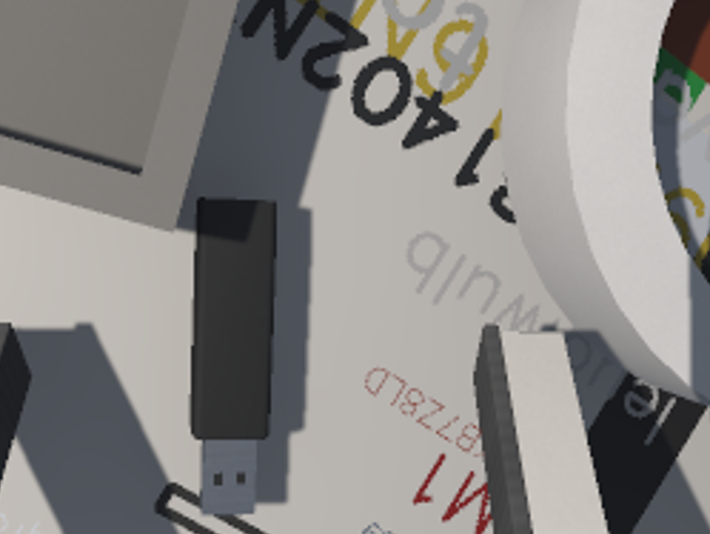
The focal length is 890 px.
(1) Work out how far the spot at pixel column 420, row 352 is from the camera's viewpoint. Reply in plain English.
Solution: Looks like 15 cm.
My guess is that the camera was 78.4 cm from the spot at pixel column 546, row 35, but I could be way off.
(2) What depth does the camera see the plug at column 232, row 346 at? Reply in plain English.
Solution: The depth is 13.2 cm.
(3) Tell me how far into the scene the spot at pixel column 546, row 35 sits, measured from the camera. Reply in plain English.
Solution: That's 13.6 cm.
